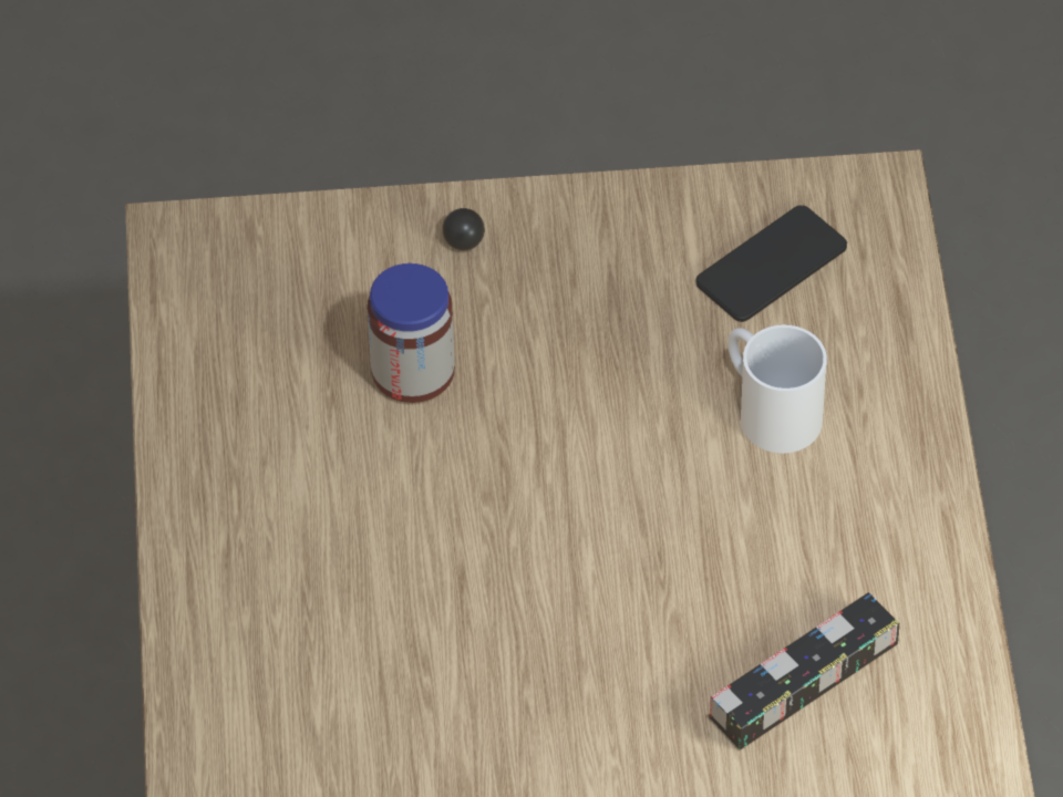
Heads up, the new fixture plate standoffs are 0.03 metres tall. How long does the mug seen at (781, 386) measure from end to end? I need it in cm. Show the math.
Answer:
Distance from the camera ~ 433.3 cm
Opposite edges: (775, 325), (783, 451)
Size in pixels = sqrt((783 - 775)**2 + (451 - 325)**2) = 126 px
Focal length ~ 4490 px
Actual size = distance from the camera * size in pixels / focal length = 433.3 * 126 / 4490 = 12.2 cm
